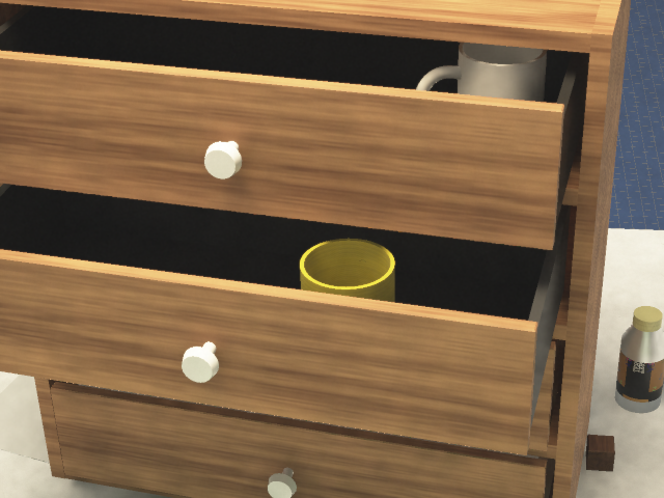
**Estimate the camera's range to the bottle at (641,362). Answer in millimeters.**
1403 mm

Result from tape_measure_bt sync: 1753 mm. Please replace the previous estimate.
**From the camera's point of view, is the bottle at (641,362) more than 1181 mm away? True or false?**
true

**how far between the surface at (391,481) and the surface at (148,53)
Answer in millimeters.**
570 mm

